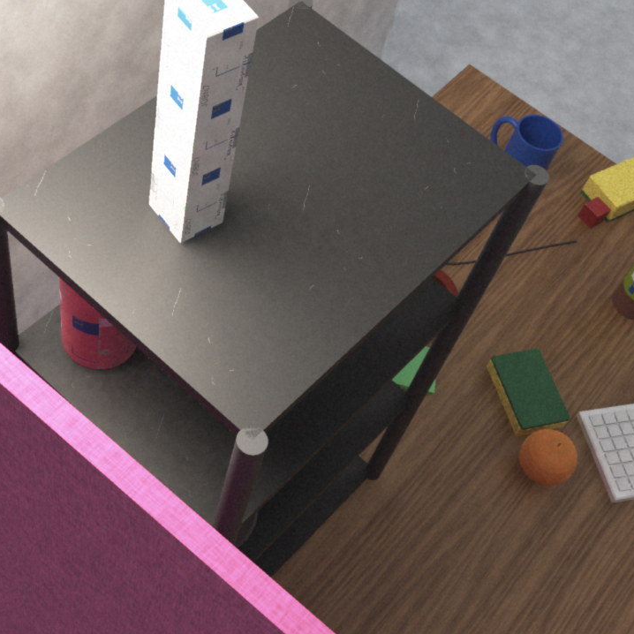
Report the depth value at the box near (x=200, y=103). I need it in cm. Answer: 64.3 centimeters
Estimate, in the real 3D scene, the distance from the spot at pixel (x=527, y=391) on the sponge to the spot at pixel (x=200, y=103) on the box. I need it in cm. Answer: 88.7 centimeters
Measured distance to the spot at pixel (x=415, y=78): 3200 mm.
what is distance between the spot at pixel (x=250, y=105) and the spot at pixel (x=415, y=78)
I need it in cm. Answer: 236.1 centimeters
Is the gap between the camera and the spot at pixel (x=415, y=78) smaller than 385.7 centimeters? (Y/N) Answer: Y
